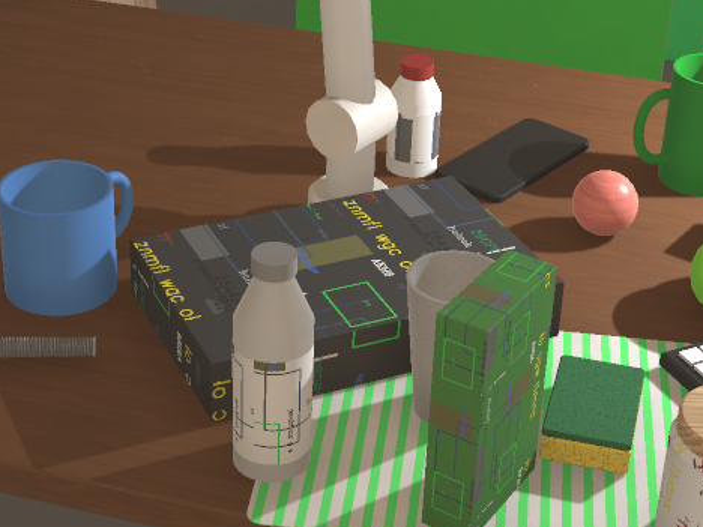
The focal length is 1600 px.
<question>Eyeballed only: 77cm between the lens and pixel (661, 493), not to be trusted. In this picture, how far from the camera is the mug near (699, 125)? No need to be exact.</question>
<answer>143cm.</answer>
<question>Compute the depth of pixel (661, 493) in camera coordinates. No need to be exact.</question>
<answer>105cm.</answer>
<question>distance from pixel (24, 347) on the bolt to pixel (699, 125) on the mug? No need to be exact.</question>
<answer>63cm.</answer>
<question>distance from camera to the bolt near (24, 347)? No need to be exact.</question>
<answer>120cm.</answer>
